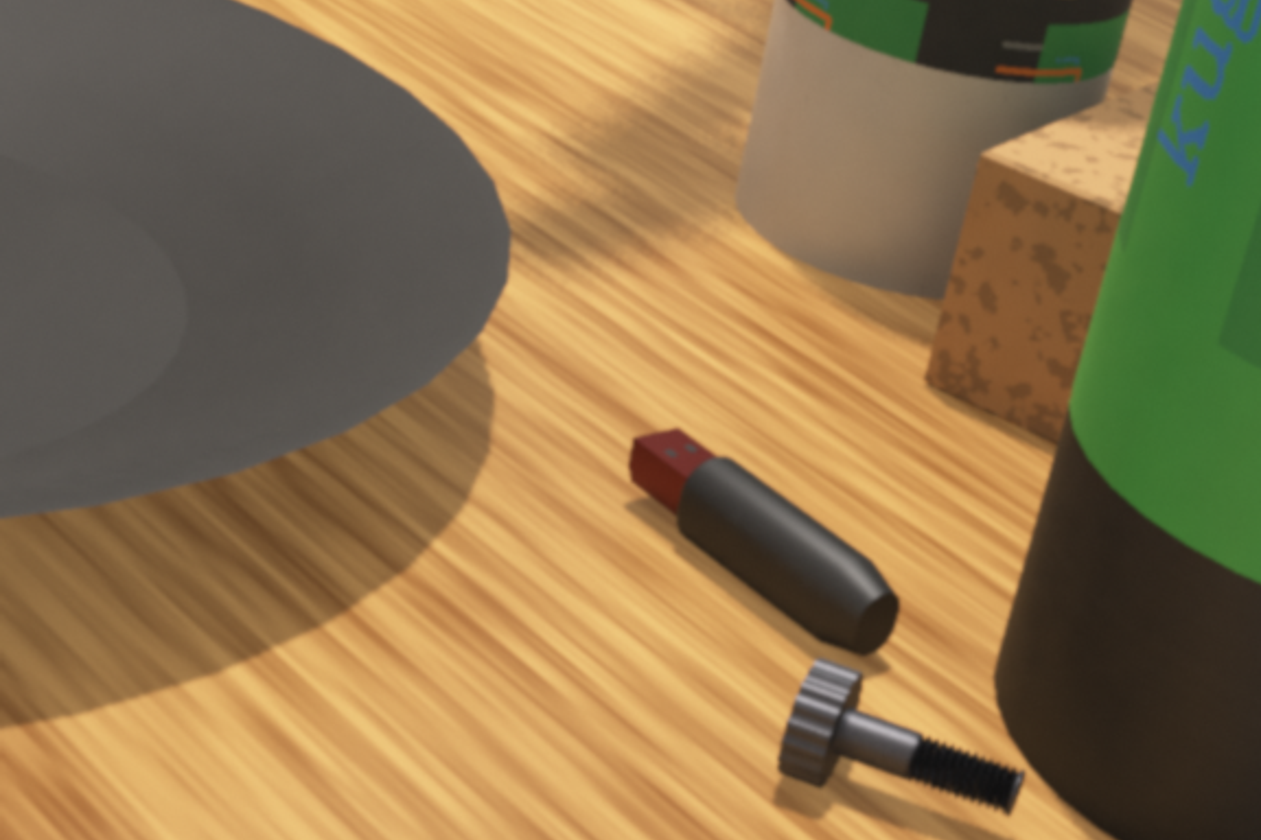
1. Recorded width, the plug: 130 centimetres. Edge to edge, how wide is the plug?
130 centimetres can't be right. It looks like about 1.2 centimetres.
